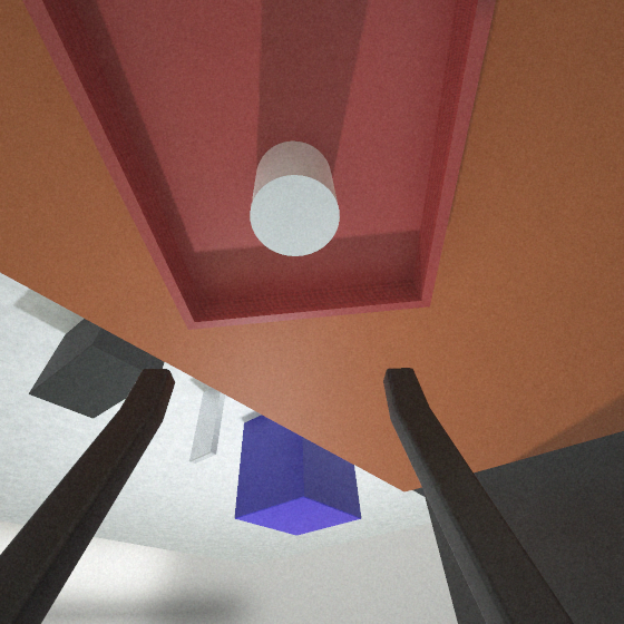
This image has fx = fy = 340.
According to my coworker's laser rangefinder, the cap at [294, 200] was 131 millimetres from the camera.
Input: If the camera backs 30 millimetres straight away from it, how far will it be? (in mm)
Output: 161
